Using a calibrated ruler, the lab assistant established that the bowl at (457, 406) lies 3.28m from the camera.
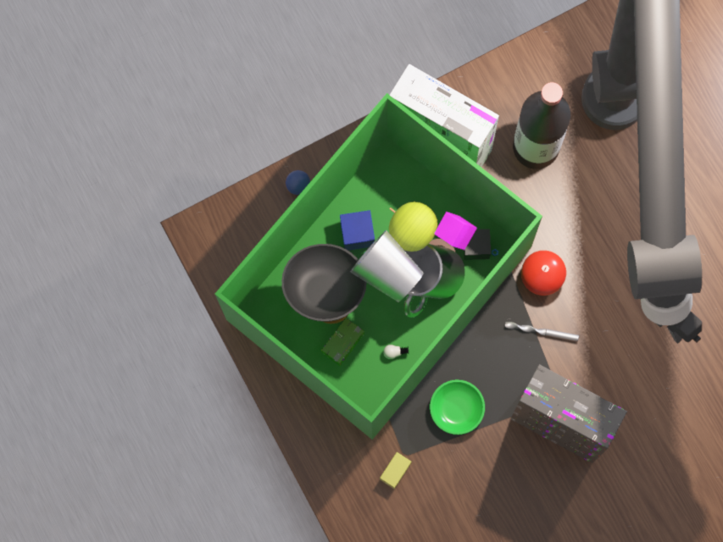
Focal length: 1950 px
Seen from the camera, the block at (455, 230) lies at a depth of 3.12m.
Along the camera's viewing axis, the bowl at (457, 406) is 3.28m out.
